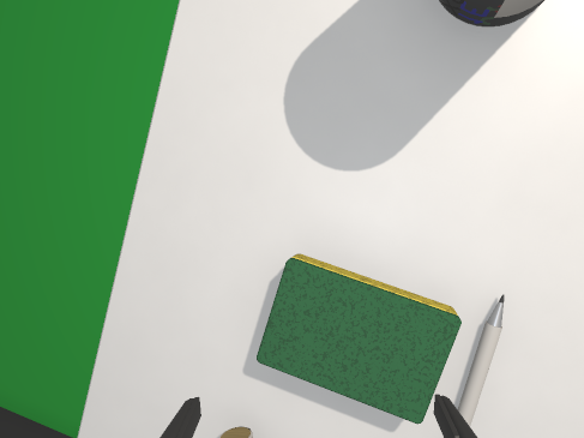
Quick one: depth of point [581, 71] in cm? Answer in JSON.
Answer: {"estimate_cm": 21}
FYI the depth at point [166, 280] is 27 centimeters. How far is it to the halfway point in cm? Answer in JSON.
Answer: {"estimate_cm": 13.5}
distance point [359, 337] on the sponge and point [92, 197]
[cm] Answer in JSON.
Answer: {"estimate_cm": 129.8}
